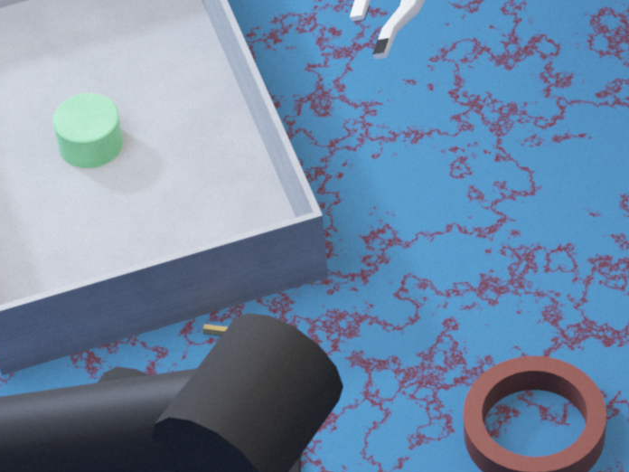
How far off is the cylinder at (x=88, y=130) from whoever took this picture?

approx. 6.9 feet

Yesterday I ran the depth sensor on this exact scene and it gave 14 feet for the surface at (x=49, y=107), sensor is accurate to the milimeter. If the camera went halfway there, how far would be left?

7 feet

